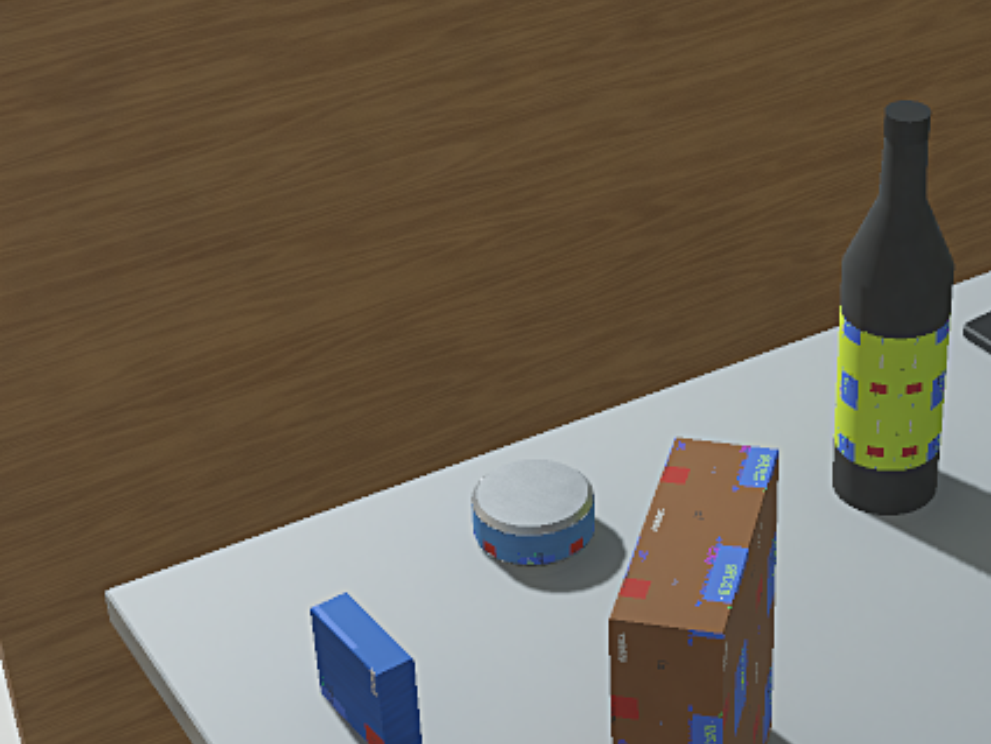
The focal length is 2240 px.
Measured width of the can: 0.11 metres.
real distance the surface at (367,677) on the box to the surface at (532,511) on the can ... 0.29 metres
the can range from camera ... 2.04 metres
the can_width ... 0.11 metres
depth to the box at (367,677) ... 1.8 metres
